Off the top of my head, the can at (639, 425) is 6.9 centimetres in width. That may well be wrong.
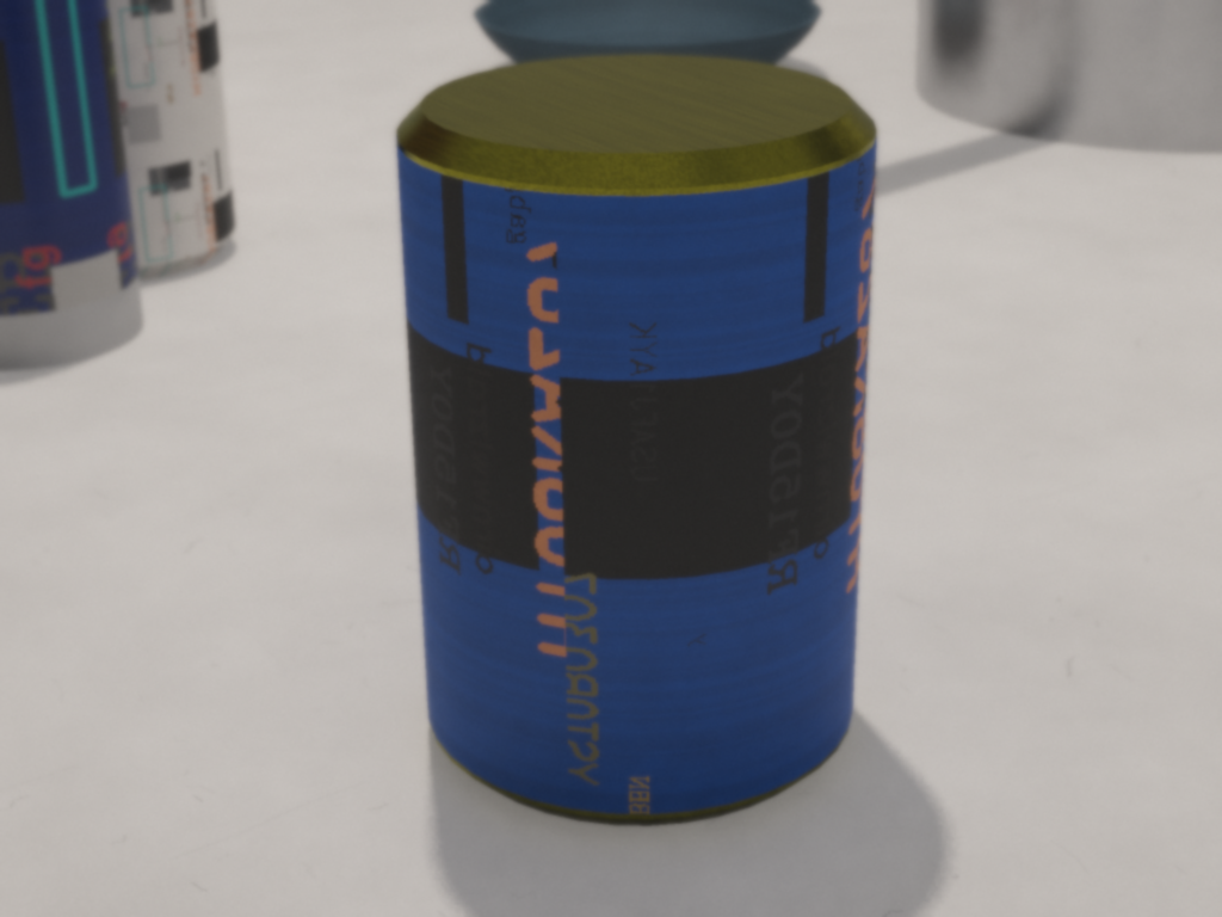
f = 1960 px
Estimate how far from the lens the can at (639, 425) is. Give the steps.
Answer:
Physical span: about 7.1 cm
Edges: (412, 440), (864, 440)
Span in the image = 864 - 412 = 452 px
Distance = focal length * physical span / span in the image = 1960 * 7.1 / 452 = 30.8 cm
